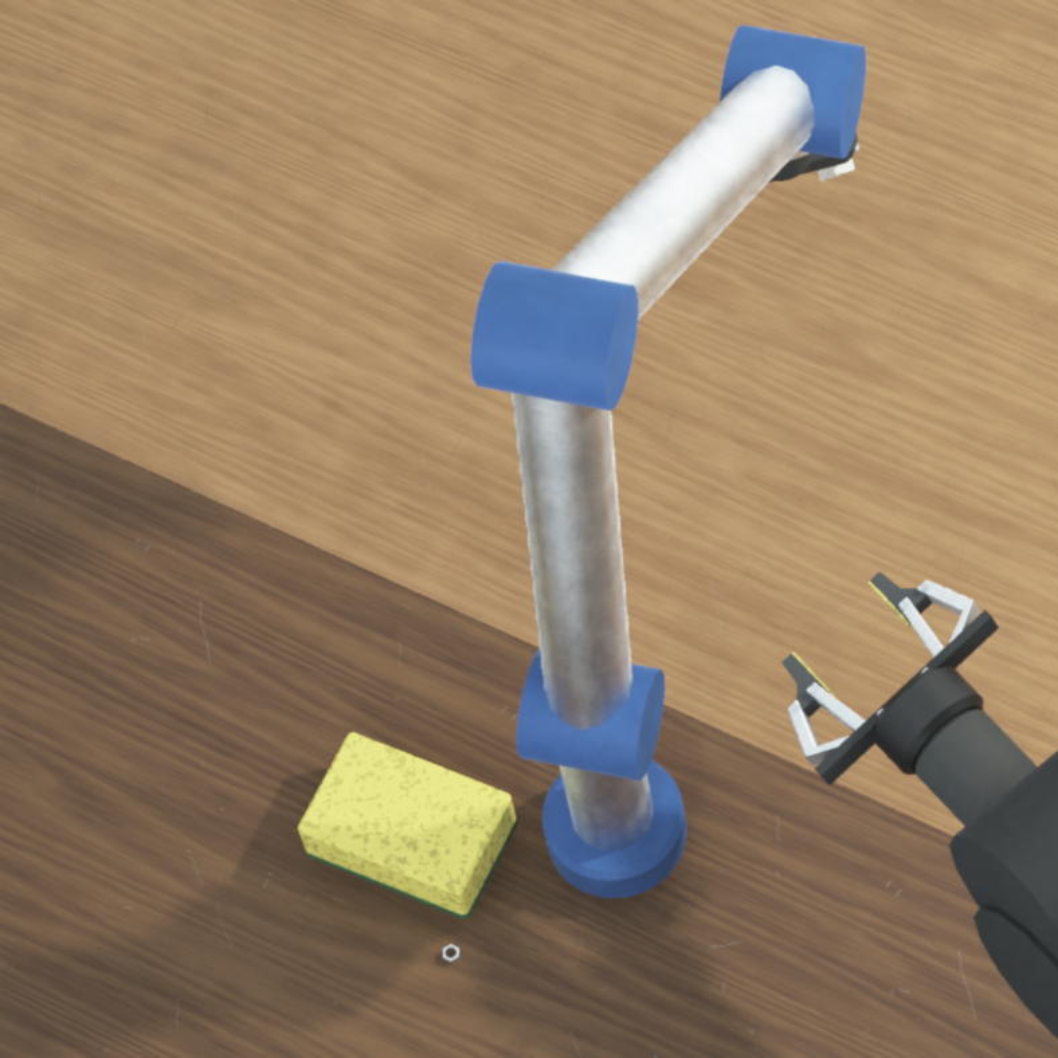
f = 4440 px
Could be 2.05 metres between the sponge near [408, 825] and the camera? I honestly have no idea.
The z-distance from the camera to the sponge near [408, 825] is 2.66 metres.
